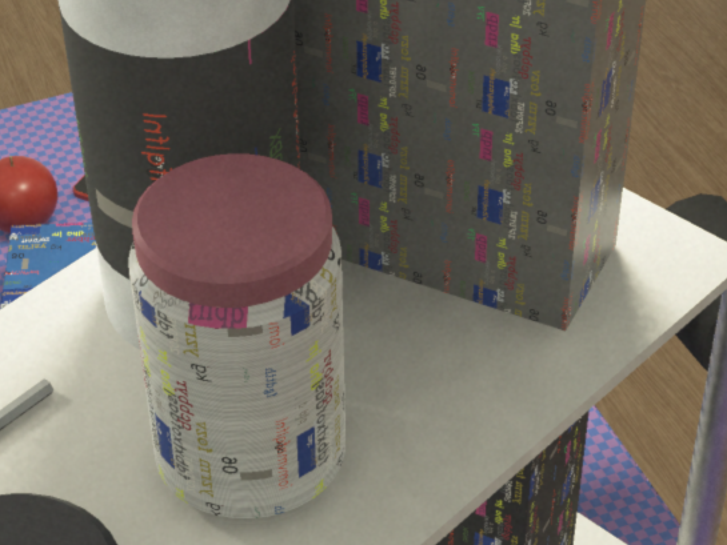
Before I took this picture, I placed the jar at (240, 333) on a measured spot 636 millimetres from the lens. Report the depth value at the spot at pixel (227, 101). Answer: Approx. 692 millimetres.
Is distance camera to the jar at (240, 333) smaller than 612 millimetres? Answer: No.
